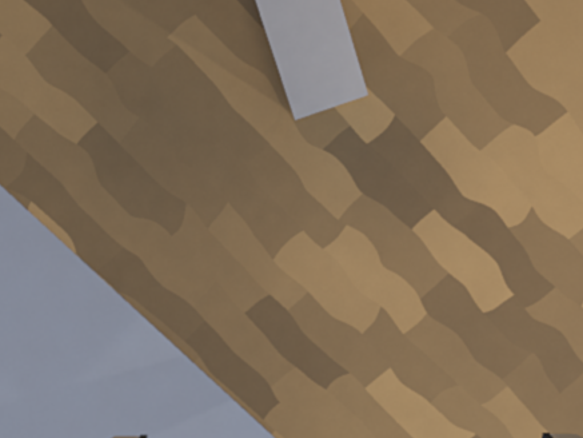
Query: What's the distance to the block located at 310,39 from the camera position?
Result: 214 mm
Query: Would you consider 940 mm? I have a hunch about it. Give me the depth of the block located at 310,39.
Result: 214 mm
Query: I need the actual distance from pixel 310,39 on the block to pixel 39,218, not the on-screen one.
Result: 174 mm
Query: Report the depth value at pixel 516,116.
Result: 261 mm
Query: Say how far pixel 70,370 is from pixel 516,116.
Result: 1279 mm
